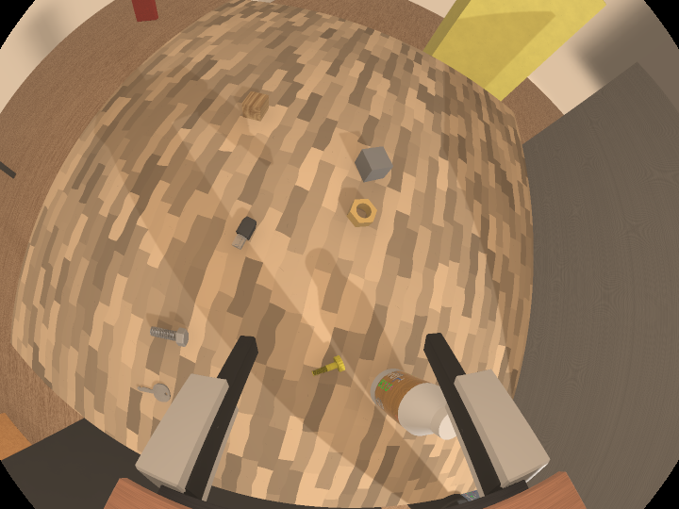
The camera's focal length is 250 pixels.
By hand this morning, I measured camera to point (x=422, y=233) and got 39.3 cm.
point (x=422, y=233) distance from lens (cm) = 39.3
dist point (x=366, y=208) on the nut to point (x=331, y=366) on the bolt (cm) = 23
